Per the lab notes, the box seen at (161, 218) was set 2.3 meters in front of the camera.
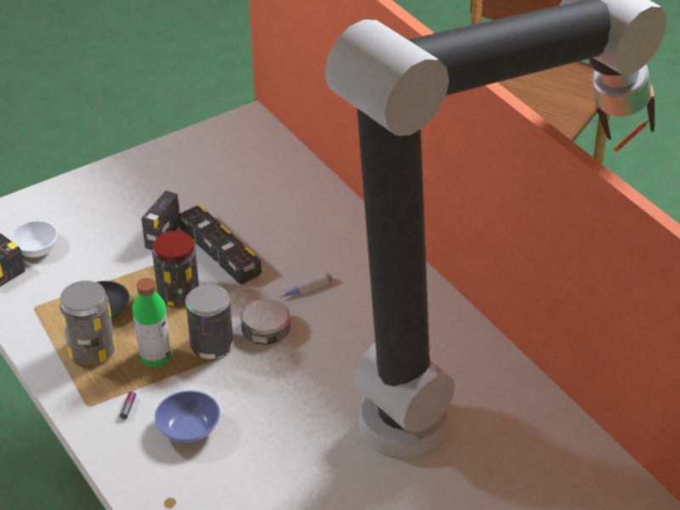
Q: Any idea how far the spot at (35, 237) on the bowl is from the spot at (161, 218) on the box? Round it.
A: approximately 0.2 meters
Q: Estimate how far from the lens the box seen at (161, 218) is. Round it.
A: 2.3 meters
